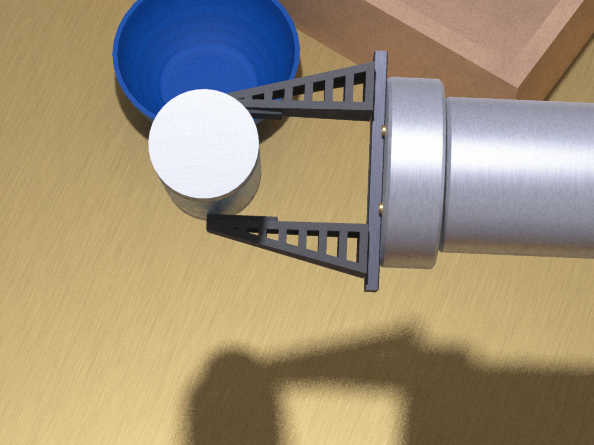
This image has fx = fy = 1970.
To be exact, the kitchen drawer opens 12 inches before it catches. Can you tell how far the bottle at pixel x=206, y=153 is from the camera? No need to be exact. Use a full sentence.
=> The bottle at pixel x=206, y=153 sits 31 inches from the camera.
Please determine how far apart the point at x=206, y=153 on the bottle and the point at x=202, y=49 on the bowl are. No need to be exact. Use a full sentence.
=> The straight-line distance between the point at x=206, y=153 on the bottle and the point at x=202, y=49 on the bowl is 18 inches.
